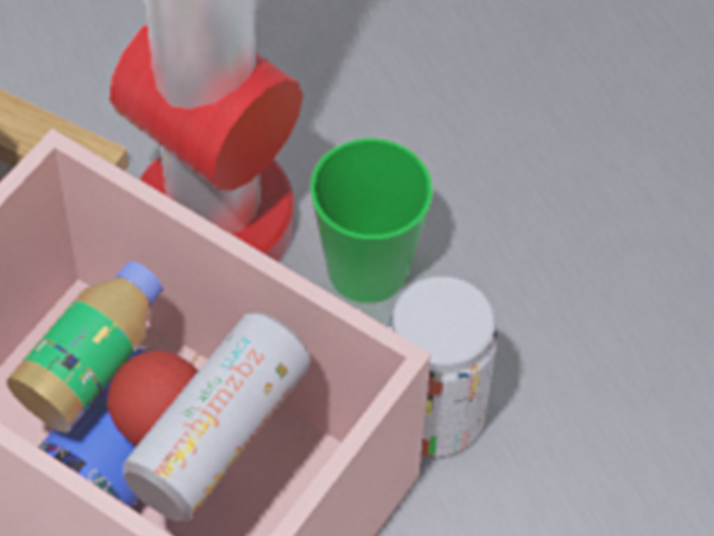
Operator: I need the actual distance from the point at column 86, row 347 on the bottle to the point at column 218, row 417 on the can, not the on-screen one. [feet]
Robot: 0.3
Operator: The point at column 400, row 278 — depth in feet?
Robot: 4.8
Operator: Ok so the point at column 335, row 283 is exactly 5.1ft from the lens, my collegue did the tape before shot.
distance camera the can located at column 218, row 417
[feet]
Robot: 4.3
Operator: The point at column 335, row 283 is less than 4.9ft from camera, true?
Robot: no
